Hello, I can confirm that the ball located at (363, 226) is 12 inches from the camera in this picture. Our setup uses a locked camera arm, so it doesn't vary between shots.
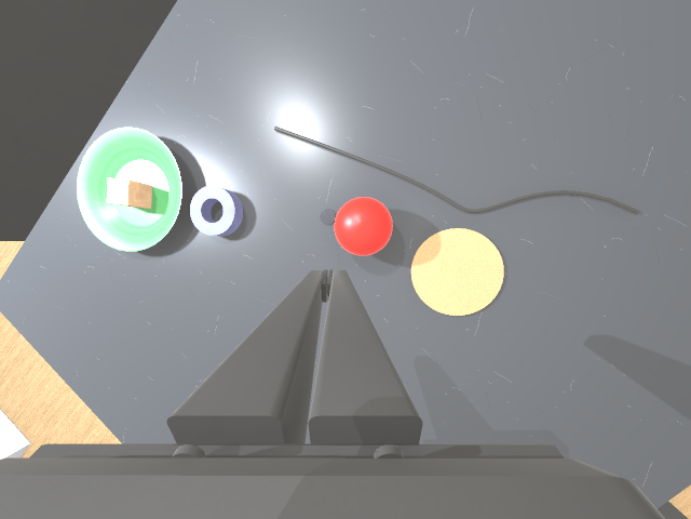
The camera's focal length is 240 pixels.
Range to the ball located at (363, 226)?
12 inches

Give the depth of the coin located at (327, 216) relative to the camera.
about 15.4 inches

